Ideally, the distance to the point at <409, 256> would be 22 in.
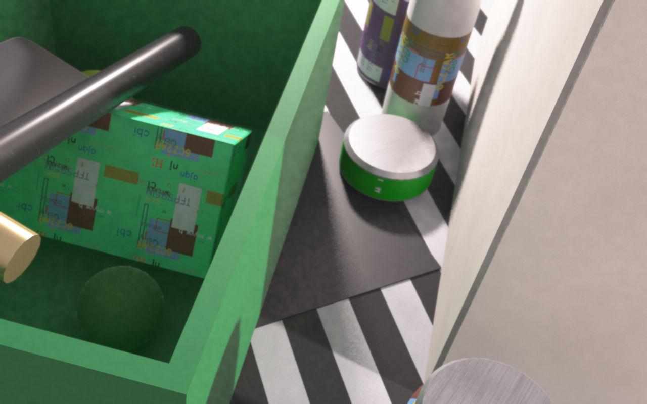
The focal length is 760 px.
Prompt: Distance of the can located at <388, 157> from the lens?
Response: 25.5 in

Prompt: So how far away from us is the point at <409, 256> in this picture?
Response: 24.4 in

